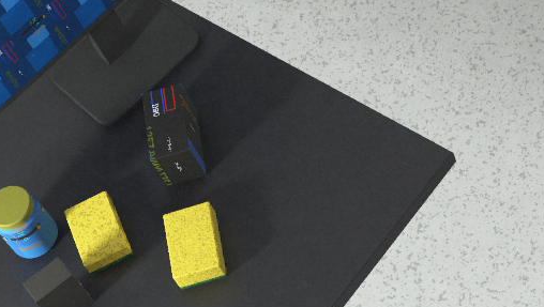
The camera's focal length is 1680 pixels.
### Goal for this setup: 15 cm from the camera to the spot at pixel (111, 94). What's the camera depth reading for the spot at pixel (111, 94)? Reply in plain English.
Seen from the camera, the spot at pixel (111, 94) lies at a depth of 272 cm.

